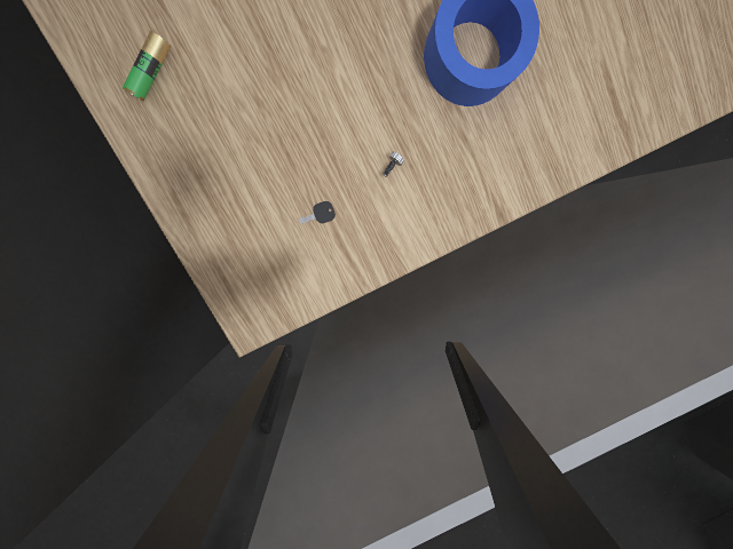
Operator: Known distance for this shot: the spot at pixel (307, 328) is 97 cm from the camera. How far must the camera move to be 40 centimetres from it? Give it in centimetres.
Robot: 57 centimetres.
